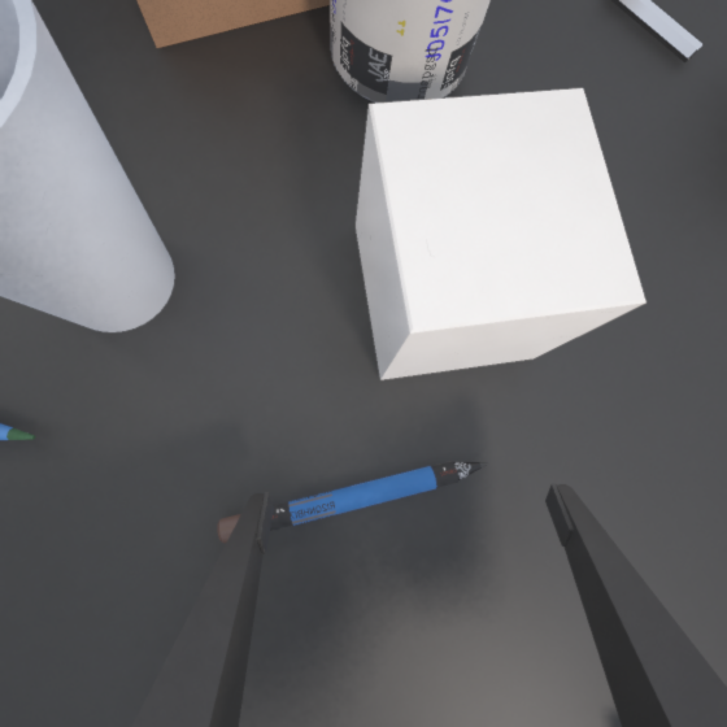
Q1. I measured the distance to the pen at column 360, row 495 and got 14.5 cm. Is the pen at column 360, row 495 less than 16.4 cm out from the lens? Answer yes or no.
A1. Yes.

